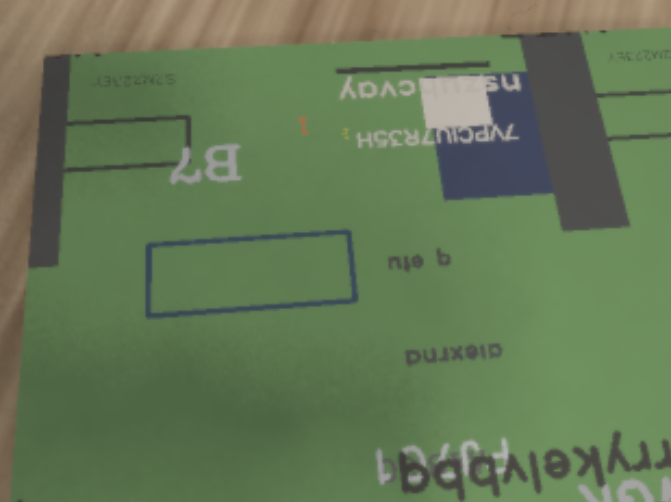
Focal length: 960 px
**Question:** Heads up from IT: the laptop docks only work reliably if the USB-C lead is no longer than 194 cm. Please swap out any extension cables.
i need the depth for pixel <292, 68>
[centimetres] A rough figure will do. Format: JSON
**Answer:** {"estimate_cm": 24}

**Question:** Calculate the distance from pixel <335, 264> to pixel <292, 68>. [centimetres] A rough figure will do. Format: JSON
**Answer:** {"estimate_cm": 5}

